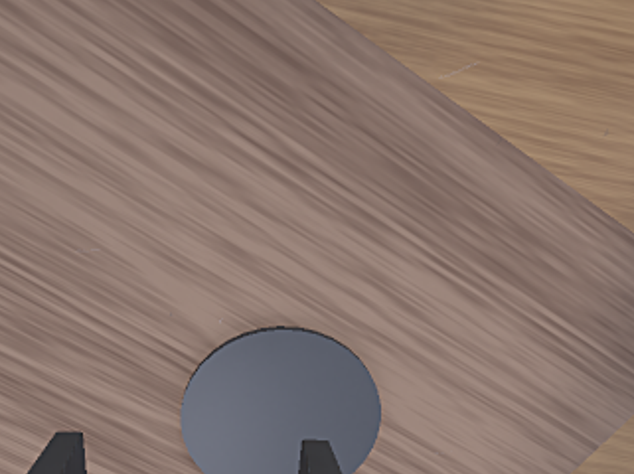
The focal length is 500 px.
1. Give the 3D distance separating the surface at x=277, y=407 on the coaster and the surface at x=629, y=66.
around 18 cm
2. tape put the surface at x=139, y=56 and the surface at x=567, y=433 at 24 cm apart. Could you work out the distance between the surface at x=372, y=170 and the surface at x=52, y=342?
around 15 cm
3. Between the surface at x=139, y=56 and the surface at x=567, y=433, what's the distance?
24 cm
